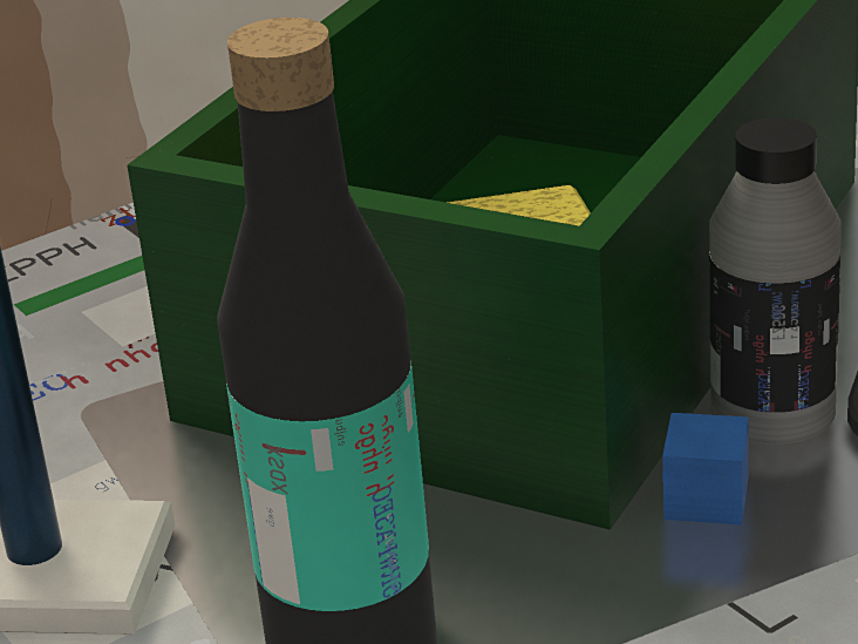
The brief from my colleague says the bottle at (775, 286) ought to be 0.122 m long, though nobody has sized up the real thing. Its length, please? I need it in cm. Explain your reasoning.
Depth ≈ 77.0 cm
Endpoints: (775, 117), (775, 443)
Apparent size = 443 - 117 = 326 px
Focal length ≈ 2000 px
Physical size = depth * apparent size / focal length = 77.0 * 326 / 2000 = 12.6 cm
